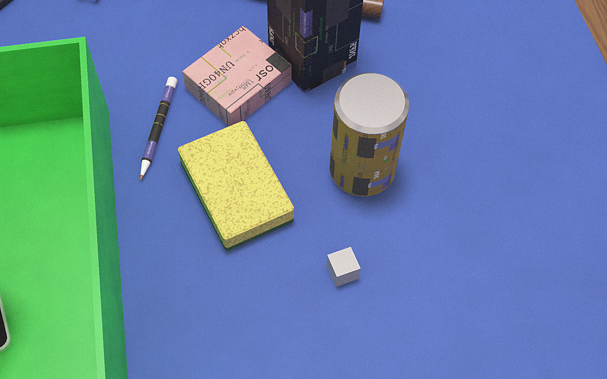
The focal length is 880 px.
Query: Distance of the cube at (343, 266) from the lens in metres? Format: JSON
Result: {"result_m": 0.802}
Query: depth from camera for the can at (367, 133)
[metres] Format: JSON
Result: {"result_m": 0.76}
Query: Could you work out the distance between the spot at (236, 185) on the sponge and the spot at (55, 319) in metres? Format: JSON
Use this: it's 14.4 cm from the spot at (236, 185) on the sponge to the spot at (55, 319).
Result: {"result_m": 0.144}
